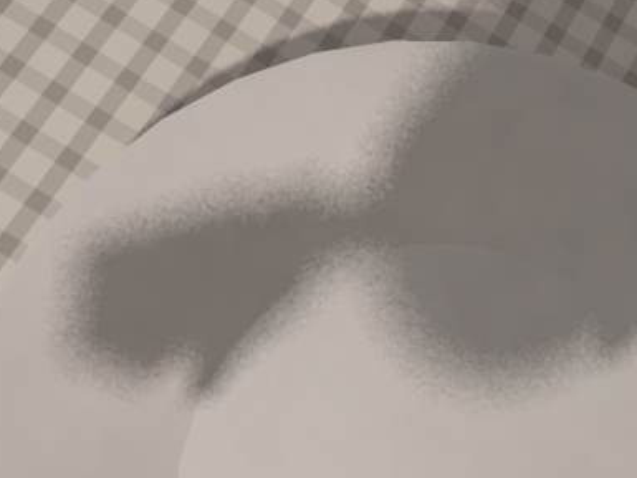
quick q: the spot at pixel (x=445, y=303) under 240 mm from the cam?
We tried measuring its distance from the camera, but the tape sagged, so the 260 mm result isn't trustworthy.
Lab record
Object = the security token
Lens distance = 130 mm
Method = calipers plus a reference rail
yes

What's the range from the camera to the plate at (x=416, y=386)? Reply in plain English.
The range from the camera to the plate at (x=416, y=386) is 202 mm.

